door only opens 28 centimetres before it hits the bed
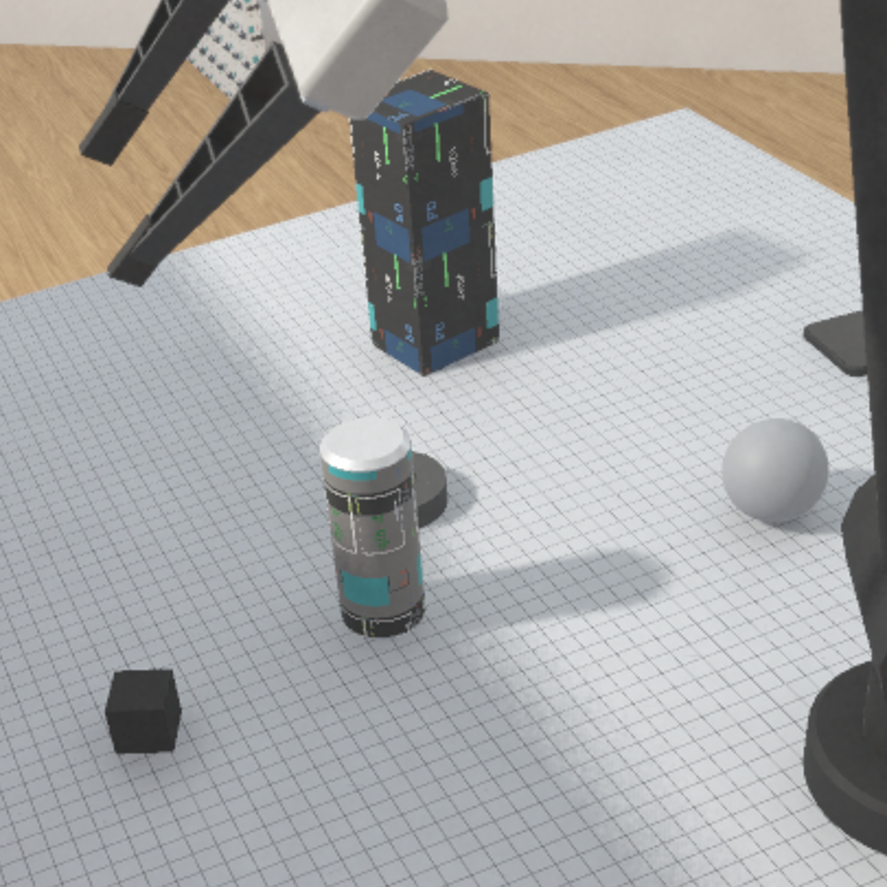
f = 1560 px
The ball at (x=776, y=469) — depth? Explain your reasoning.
Physical size ~ 6.5 cm
Edges: (721, 469), (828, 469)
Size in pixels = 828 - 721 = 107 px
Depth = focal length * physical size / size in pixels = 1560 * 6.5 / 107 = 94.8 cm
